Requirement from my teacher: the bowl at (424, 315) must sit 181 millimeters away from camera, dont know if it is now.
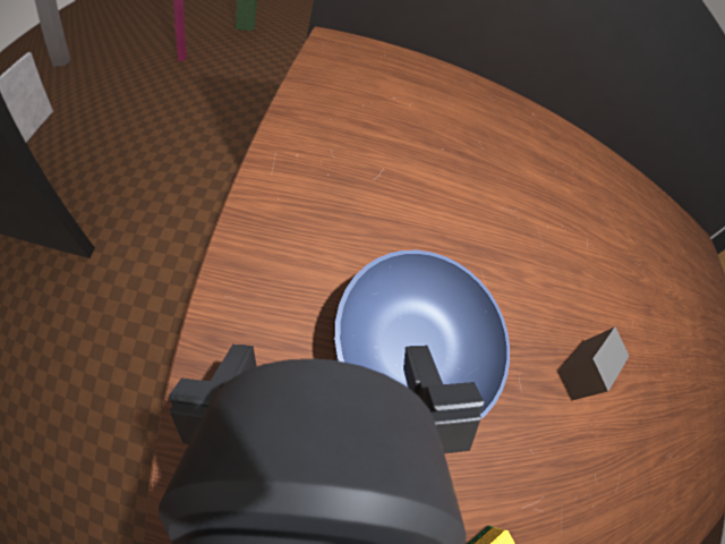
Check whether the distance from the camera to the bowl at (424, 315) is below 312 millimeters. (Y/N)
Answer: Y
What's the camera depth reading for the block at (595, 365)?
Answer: roughly 219 millimeters
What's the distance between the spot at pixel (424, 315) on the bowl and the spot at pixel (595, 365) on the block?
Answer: roughly 162 millimeters
